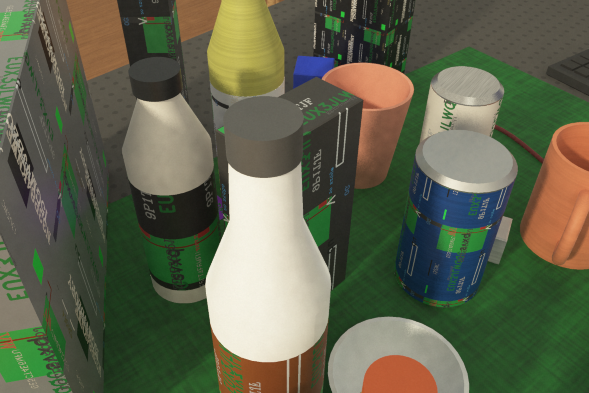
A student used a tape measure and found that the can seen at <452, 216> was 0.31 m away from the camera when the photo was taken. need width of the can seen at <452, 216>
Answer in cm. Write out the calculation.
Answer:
Depth: about 31.0 cm (your figure)
Edge pixels: (406, 203), (496, 233)
Span in the image = sqrt((496 - 406)^2 + (233 - 203)^2) = 95 px
Focal length: about 580 px
Physical span = depth * span in the image / focal length = 31.0 * 95 / 580 = 5.1 cm
